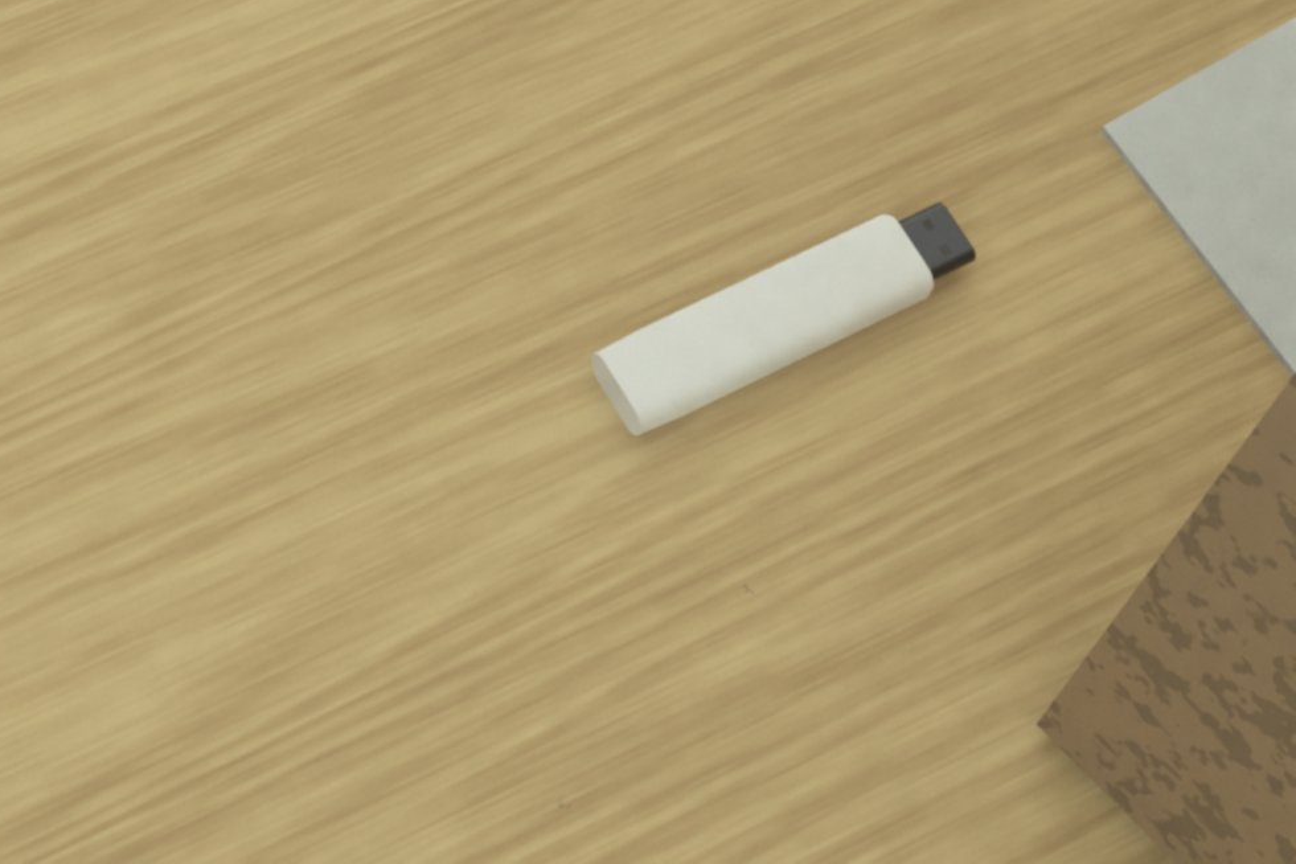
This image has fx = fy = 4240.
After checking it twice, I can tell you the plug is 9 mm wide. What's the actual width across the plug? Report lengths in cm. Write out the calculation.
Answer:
Physical size ≈ 0.9 cm (given)
No estimate is needed, so the answer is 0.9 cm.
